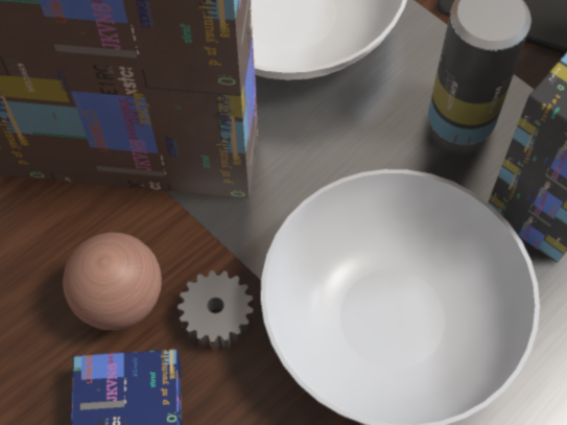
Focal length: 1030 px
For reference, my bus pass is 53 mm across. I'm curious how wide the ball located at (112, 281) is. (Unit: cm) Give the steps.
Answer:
Distance ≈ 68.7 cm
Edges: (78, 315), (146, 246)
Size in the image = √((146 - 78)² + (315 - 246)²) = 97 px
Actual size = distance · size in the image / focal length = 68.7 · 97 / 1030 = 6.5 cm
